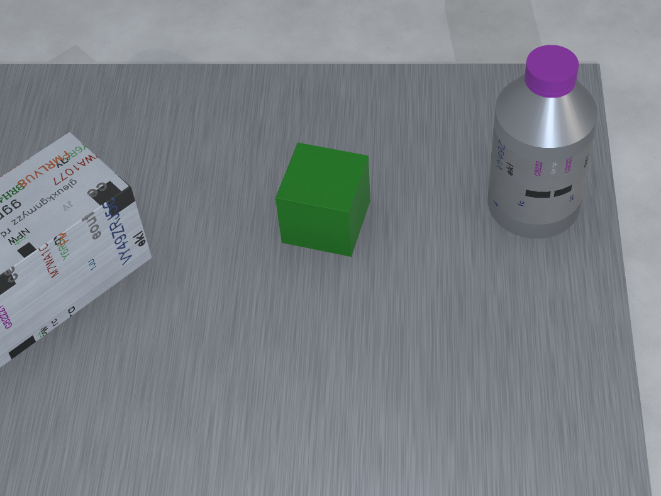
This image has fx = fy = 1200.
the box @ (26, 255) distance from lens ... 69.3 centimeters
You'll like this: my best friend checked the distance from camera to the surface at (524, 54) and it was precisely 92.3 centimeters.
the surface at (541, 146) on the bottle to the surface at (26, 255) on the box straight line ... 32.1 centimeters
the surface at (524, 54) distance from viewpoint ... 92.3 centimeters
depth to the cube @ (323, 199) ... 78.1 centimeters
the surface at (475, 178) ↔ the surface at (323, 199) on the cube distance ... 12.8 centimeters
